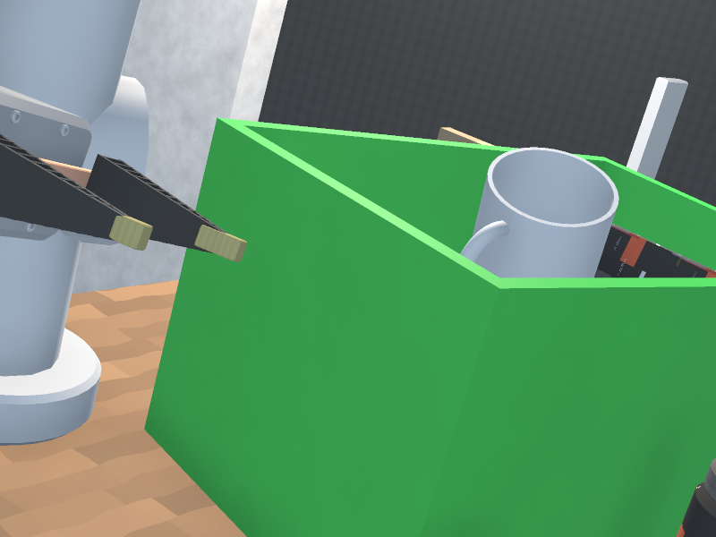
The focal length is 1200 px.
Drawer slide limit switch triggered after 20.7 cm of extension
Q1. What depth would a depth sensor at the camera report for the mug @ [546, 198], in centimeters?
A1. around 81.1 cm

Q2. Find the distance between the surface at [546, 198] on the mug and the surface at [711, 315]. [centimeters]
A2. around 16.3 cm

